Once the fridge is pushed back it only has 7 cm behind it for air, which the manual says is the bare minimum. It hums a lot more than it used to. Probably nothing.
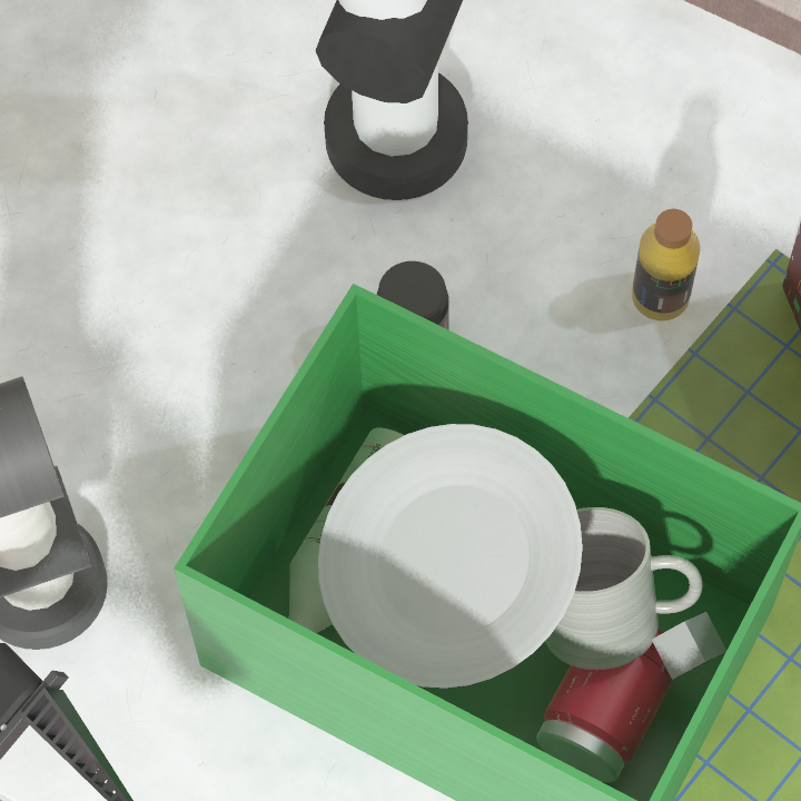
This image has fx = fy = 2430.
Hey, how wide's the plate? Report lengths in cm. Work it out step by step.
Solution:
Depth ≈ 180.5 cm
Edges: (337, 496), (565, 611)
Size in the image = √((565 - 337)² + (611 - 496)²) = 255 px
Physical size = depth · size in the image / focal length = 180.5 · 255 / 2430 = 18.9 cm
